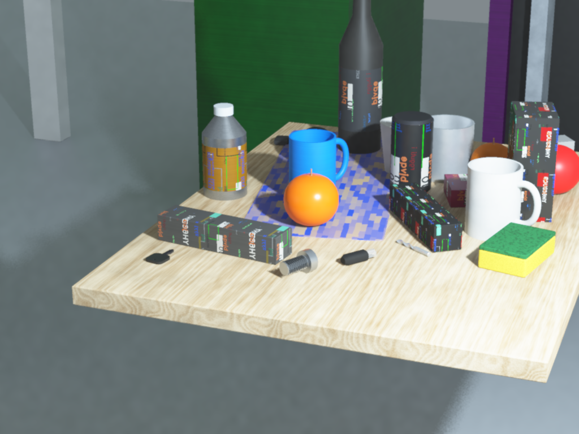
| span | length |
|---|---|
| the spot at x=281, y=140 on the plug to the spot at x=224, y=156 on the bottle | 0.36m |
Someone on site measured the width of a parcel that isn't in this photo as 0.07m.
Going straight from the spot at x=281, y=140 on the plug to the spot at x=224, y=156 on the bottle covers 0.36m.
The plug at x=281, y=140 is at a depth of 2.59m.
